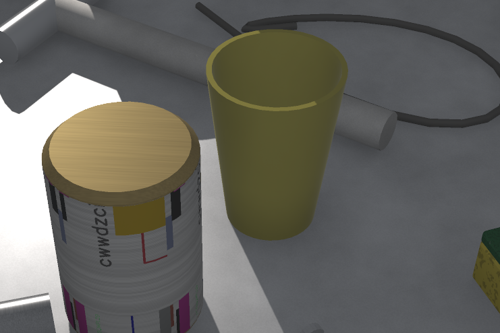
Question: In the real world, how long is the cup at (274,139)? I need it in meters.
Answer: About 0.115m

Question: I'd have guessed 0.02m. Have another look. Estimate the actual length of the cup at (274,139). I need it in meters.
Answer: About 0.115m

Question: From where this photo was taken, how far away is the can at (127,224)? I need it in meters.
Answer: About 0.452m

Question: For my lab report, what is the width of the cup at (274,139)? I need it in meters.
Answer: About 0.064m

